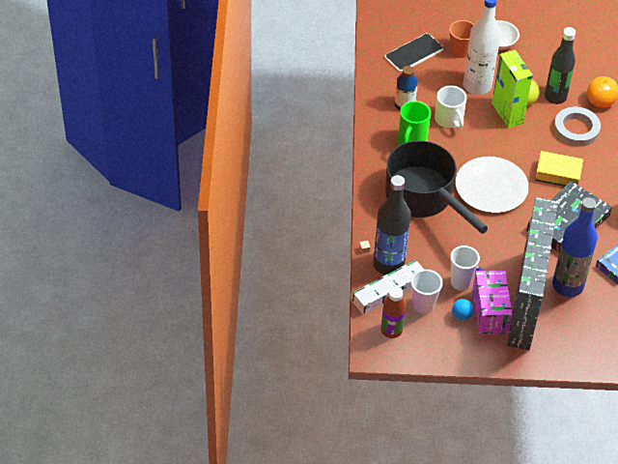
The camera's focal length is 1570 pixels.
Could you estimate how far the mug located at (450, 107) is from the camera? 3.96 m
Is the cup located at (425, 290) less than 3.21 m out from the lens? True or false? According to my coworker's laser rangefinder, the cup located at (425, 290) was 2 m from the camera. true
